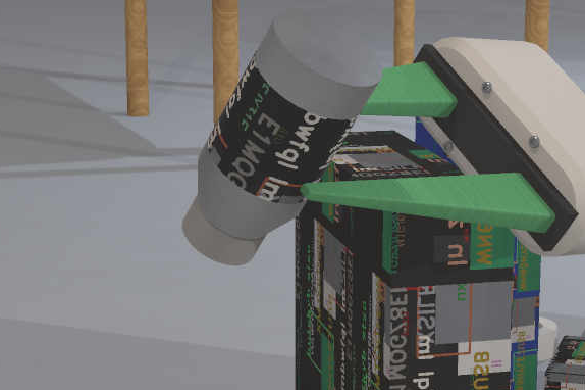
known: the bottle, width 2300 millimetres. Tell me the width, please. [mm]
That 2300 millimetres doesn't fit this picture. I'd estimate 42 millimetres.
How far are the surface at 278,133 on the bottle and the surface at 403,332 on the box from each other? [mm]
Around 231 millimetres.
